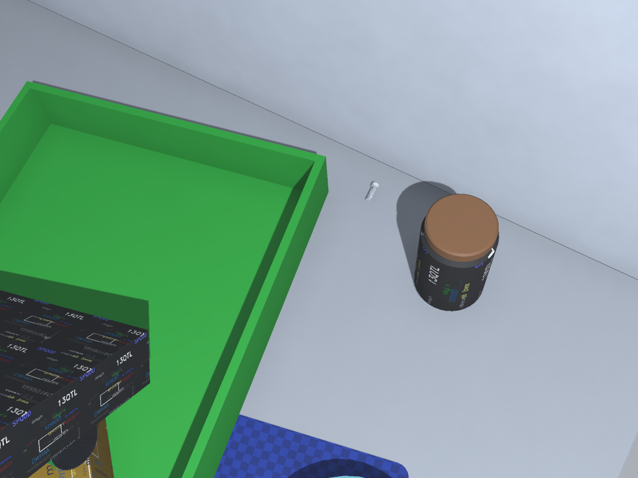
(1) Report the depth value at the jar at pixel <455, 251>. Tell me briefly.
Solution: In camera coordinates, the jar at pixel <455, 251> has a depth of 718 mm.
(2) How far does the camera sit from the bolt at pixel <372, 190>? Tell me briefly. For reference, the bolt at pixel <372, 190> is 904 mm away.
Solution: The camera is separated from the bolt at pixel <372, 190> by 904 mm.
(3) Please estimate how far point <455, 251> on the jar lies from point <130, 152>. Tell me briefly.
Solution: A string stretched from point <455, 251> on the jar to point <130, 152> would measure 461 mm.
